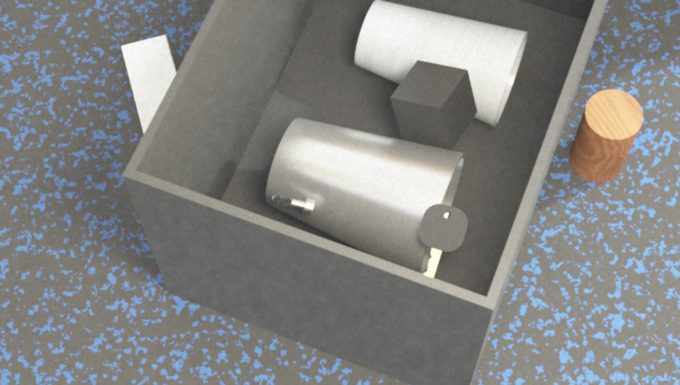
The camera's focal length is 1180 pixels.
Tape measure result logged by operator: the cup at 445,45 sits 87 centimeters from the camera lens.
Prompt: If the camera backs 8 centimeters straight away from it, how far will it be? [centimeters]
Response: 95 centimeters

